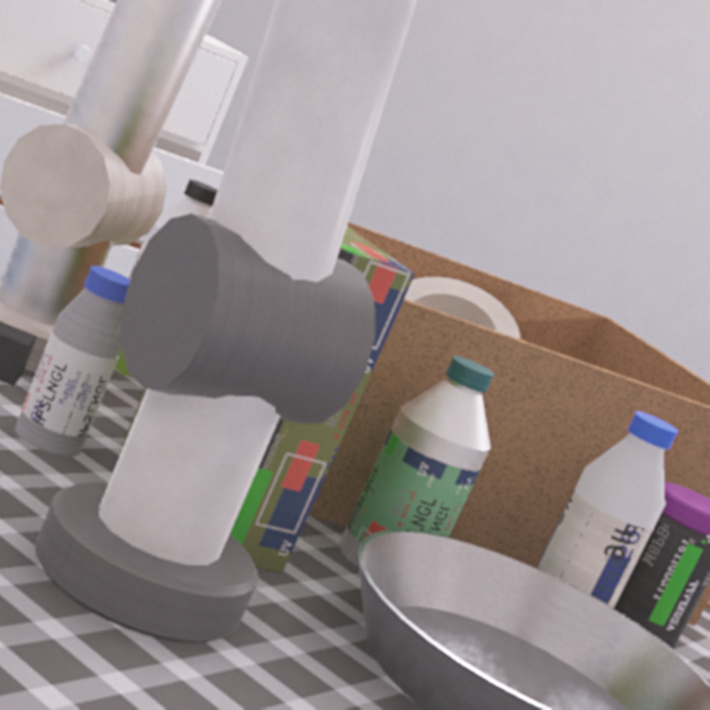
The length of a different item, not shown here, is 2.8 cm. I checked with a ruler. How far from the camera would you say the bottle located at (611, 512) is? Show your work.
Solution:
Real size ≈ 12.4 cm
Edges: (575, 585), (657, 421)
Size in pixels = √((657 − 575)² + (585 − 421)²) = 183 px
Focal length ≈ 1500 px
Distance = focal length × real size / size in pixels = 1500 × 12.4 / 183 = 101.6 cm
